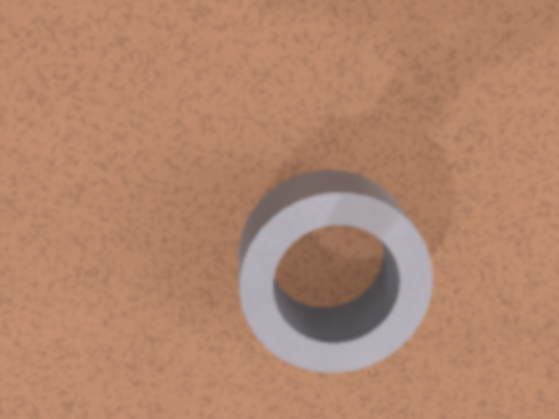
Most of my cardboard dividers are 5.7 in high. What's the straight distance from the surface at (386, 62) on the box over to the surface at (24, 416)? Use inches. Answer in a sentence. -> I get 5.6 in.
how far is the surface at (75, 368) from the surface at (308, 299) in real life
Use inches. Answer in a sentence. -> It comes to 2.7 in.
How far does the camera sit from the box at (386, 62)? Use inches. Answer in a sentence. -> I'd say 7.1 in.
